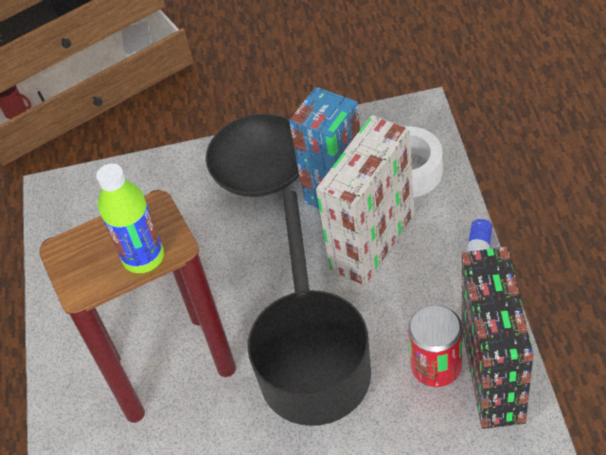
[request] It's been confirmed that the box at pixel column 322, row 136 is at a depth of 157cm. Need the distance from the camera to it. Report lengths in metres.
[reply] 1.57 metres
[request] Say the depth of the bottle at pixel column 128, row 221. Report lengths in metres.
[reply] 1.24 metres
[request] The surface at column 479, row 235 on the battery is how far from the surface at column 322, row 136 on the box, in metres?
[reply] 0.29 metres
